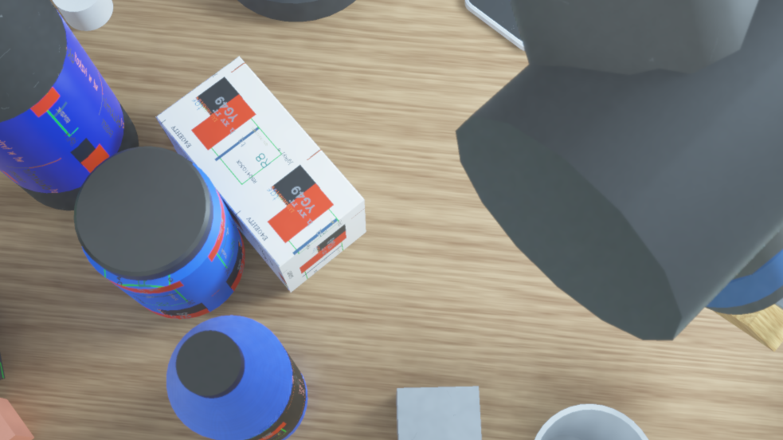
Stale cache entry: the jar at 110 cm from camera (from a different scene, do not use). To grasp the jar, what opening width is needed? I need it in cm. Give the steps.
Distance ~ 50.2 cm
Edge pixels: (119, 288), (205, 174)
Apparent span = sqrt((205 - 119)**2 + (288 - 174)**2) = 143 px
Focal length ~ 890 px
Physical span = distance * apparent span / focal length = 50.2 * 143 / 890 = 8.1 cm
